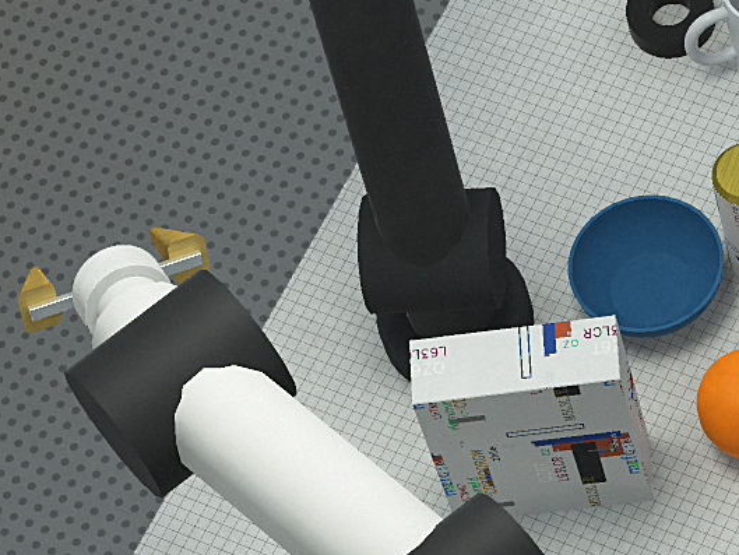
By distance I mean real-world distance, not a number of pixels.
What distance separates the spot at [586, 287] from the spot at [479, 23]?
0.27 metres
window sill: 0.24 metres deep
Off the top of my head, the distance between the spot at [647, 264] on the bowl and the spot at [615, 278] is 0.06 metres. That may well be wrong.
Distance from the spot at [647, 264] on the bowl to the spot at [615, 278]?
0.03 metres
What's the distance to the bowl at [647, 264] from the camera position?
3.34 metres
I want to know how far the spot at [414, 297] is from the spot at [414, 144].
0.17 metres
